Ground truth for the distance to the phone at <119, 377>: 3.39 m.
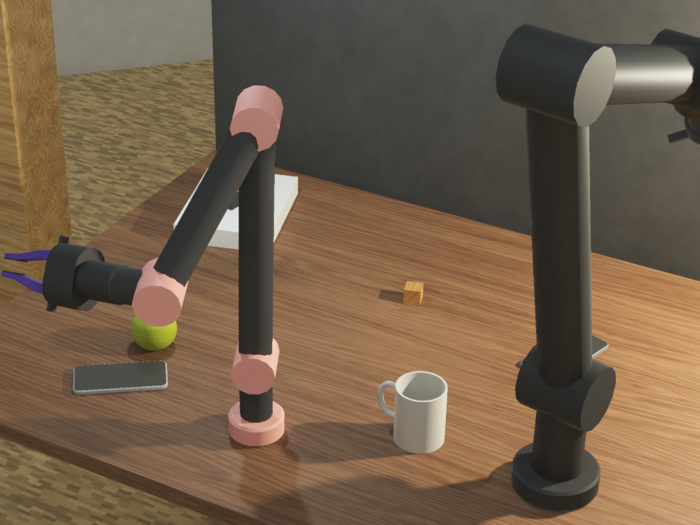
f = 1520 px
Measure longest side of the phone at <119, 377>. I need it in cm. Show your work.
Depth ~ 339.0 cm (your figure)
Opposite edges: (73, 380), (166, 374)
Apparent size = sqrt((166 - 73)**2 + (380 - 374)**2) = 93 px
Physical size = depth * apparent size / focal length = 339.0 * 93 / 1520 = 20.7 cm
